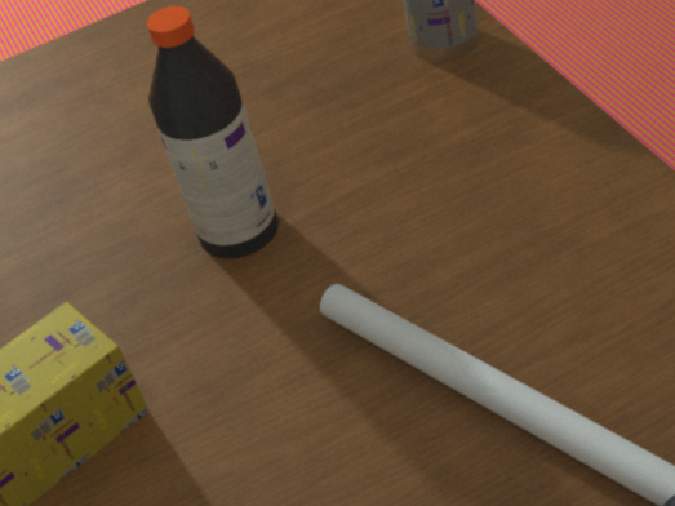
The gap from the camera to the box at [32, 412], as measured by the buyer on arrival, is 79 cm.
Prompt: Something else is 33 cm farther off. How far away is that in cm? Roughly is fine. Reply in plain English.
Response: That comes to 112 cm.

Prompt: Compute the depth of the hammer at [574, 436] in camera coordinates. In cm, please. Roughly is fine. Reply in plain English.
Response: It's 75 cm away.

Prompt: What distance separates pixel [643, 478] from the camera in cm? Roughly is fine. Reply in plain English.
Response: 73 cm.

